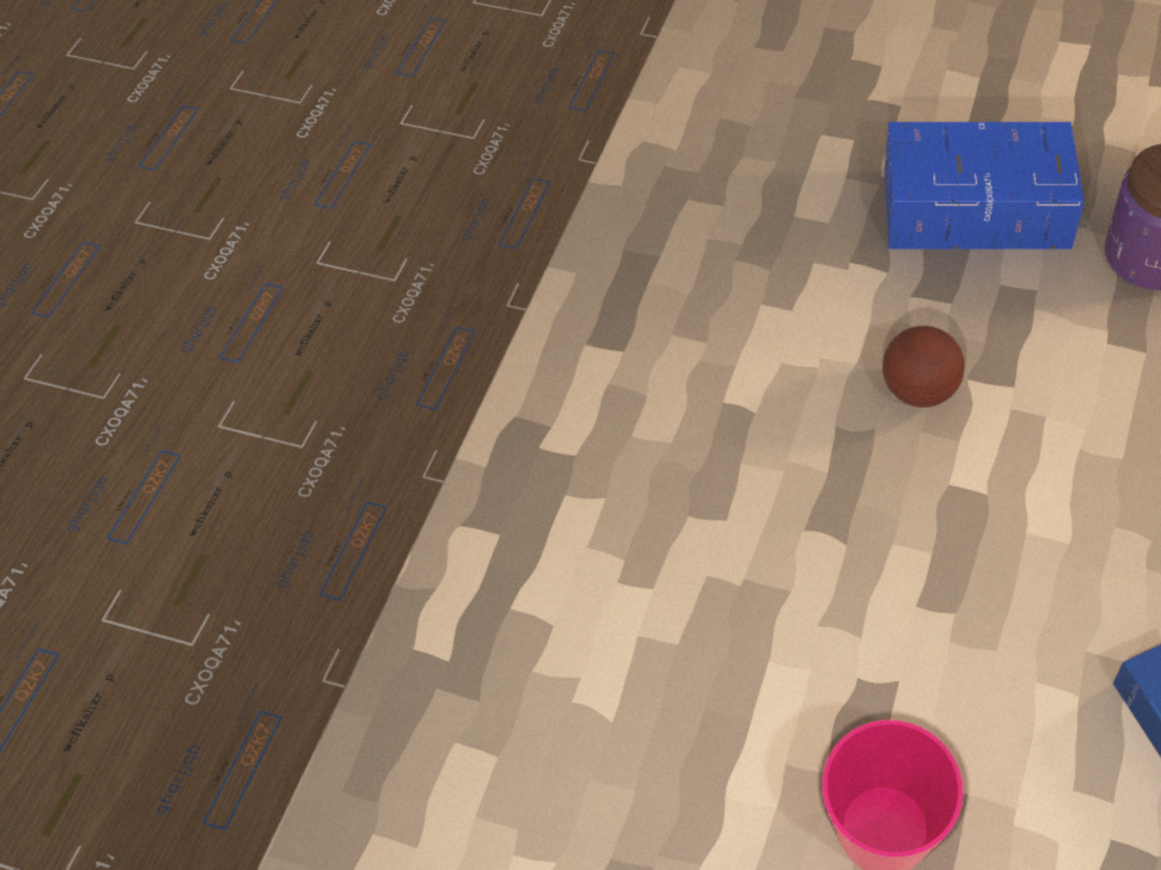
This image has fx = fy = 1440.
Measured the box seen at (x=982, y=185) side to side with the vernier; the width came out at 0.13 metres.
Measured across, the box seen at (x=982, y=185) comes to 0.13 metres.
